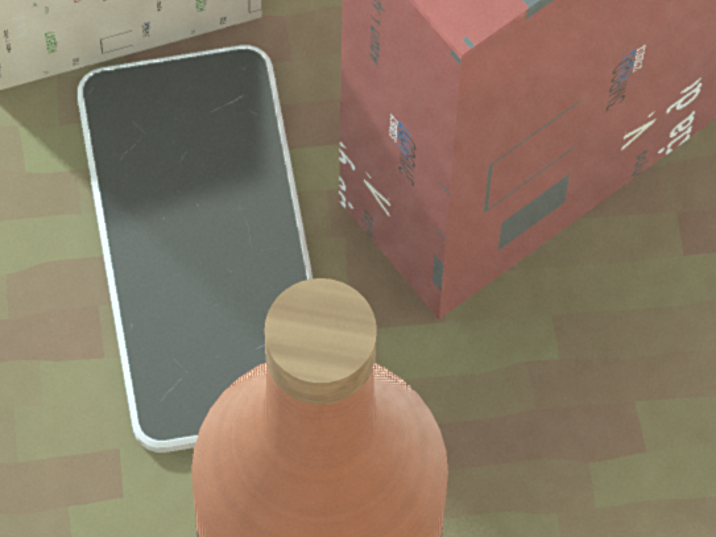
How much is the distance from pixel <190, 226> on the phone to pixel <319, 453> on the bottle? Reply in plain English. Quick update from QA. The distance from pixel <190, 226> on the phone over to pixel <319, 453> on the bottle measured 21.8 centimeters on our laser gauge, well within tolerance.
From pixel <190, 226> on the phone to pixel <319, 453> on the bottle it is 21.8 centimeters.
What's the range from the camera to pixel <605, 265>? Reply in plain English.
Measured from the camera, pixel <605, 265> is 97.7 centimeters away.
